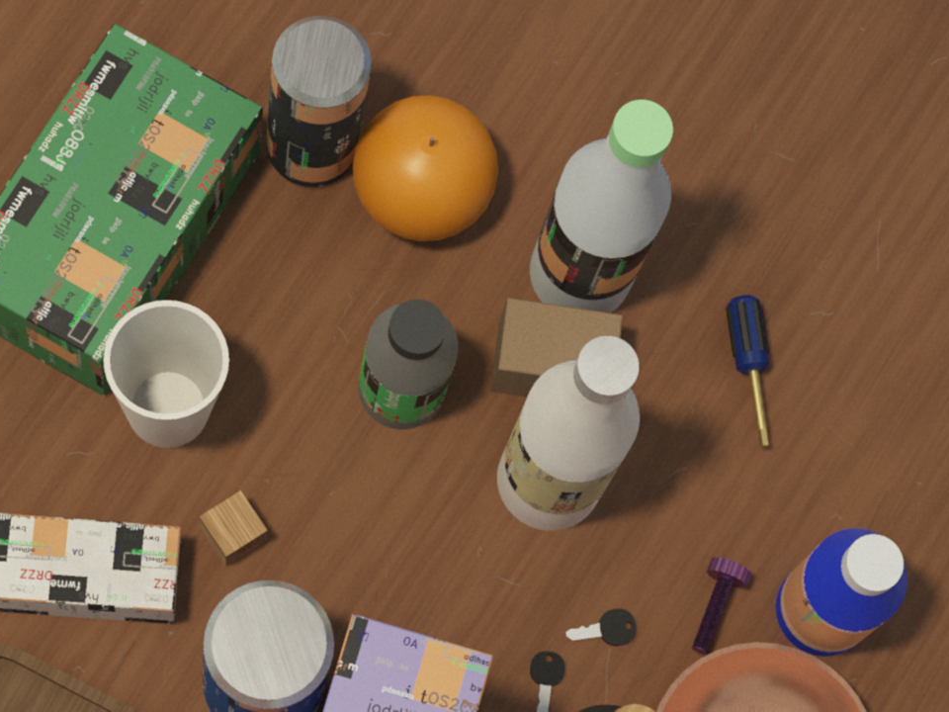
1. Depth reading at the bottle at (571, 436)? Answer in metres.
In camera coordinates, the bottle at (571, 436) has a depth of 1.39 m.
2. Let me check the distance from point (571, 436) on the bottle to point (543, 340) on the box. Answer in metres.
The Euclidean distance from point (571, 436) on the bottle to point (543, 340) on the box measures 0.14 m.
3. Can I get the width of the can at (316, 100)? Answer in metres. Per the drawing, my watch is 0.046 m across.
The true width of the can at (316, 100) is 0.05 m.
